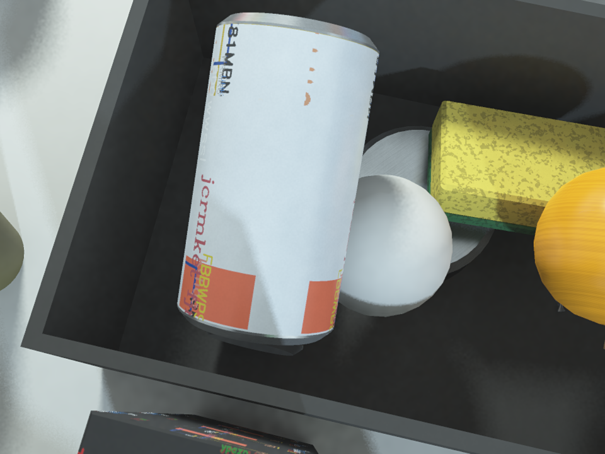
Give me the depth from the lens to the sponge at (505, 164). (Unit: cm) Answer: 34cm, roughly.
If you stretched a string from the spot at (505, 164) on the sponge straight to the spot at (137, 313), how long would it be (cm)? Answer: Around 21cm.
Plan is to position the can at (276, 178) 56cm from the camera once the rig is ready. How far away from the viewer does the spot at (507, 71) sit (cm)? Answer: Maybe 37cm.
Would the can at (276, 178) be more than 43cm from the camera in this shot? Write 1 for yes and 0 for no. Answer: 0
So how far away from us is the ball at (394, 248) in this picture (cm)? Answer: Close to 30cm.
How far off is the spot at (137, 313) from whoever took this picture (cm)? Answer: About 40cm from the camera.
